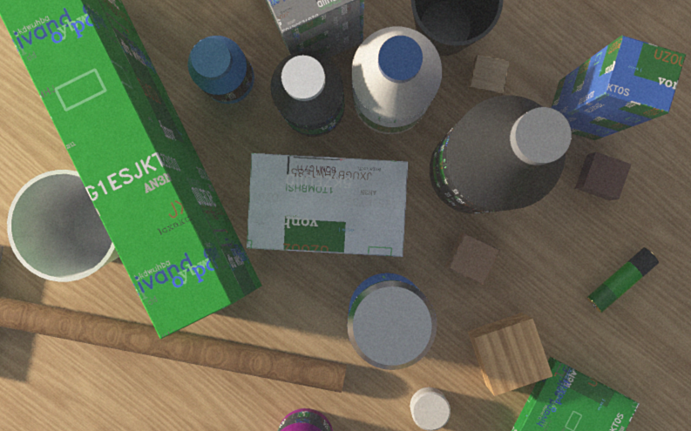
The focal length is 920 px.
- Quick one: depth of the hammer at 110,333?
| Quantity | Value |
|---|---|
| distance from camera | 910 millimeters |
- From what you told me, 910 millimeters.
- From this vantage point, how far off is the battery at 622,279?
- 912 millimeters from the camera.
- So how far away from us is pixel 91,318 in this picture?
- That's 917 millimeters.
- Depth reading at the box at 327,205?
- 855 millimeters.
